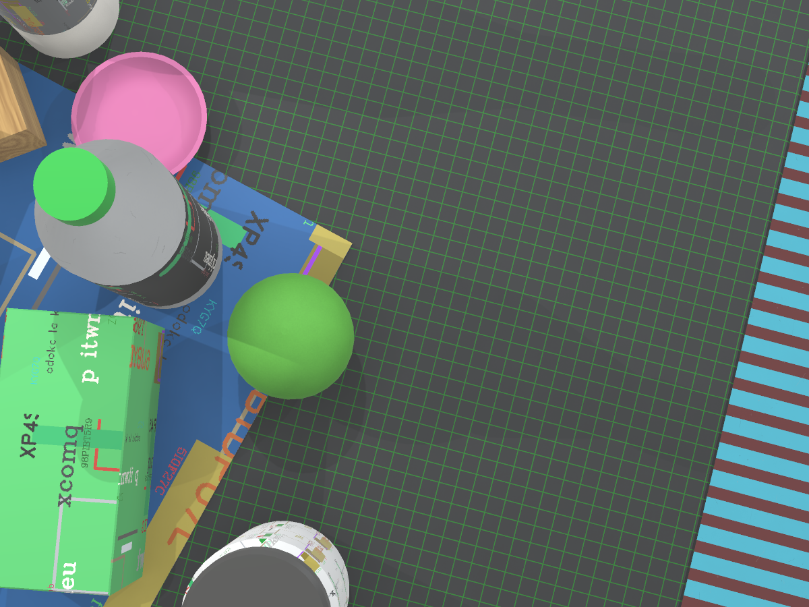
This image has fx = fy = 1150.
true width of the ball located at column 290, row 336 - 2.5 in
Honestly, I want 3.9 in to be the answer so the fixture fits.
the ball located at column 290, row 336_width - 2.5 in
